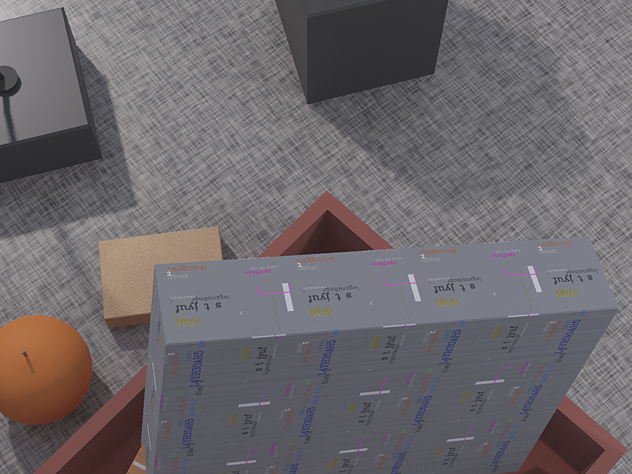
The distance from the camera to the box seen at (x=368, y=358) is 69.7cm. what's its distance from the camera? 69.7cm
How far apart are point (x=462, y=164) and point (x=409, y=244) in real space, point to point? 8.9cm
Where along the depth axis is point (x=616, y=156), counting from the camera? 103.2cm
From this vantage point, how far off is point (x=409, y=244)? 100cm
